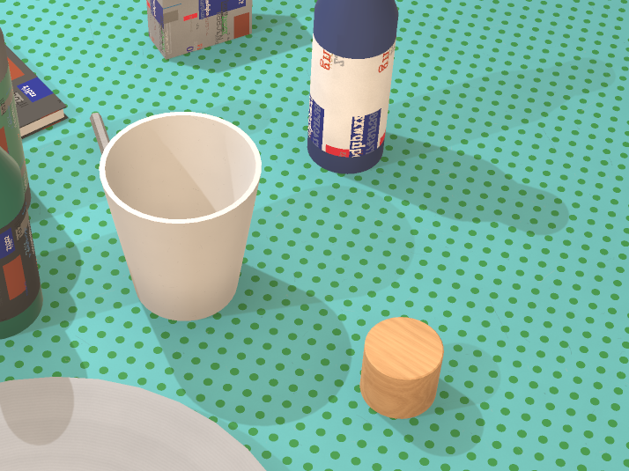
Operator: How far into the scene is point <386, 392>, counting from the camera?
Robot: approx. 664mm
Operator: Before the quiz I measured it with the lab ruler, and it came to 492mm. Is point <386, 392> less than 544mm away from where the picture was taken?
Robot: yes
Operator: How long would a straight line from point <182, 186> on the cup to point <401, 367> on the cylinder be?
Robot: approx. 127mm
